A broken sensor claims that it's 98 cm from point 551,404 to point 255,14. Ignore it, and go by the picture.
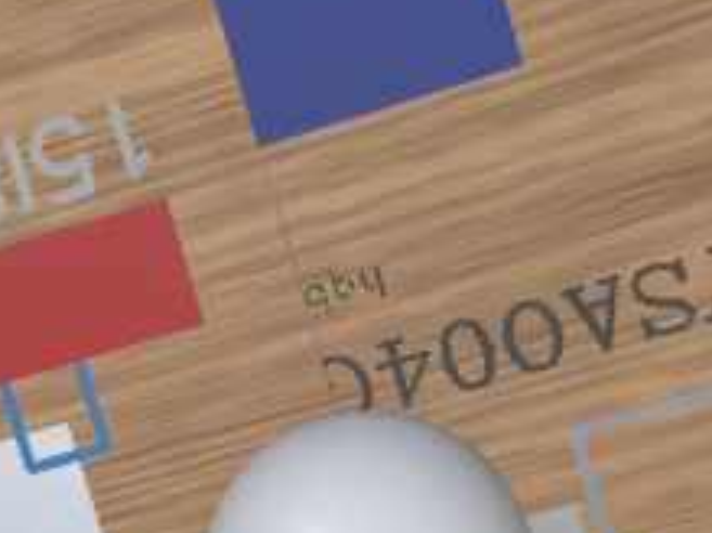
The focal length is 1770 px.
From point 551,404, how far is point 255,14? 8.8 cm
